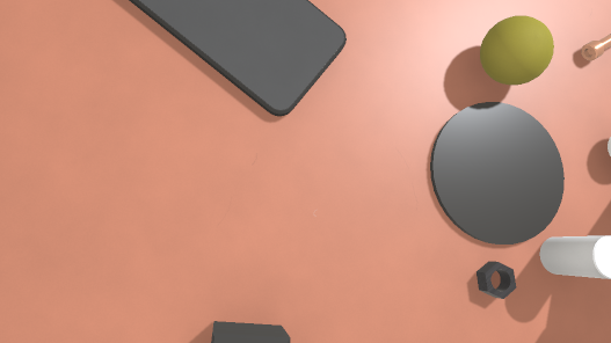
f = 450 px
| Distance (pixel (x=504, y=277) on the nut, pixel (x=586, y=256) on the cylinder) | 46 millimetres. |
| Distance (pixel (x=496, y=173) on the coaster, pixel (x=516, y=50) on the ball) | 77 millimetres. |
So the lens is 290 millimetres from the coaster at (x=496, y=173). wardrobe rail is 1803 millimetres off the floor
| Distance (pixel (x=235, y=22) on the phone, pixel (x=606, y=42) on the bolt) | 258 millimetres. |
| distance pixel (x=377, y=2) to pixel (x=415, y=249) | 163 millimetres. |
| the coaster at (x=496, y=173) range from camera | 290 millimetres. |
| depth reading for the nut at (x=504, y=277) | 278 millimetres. |
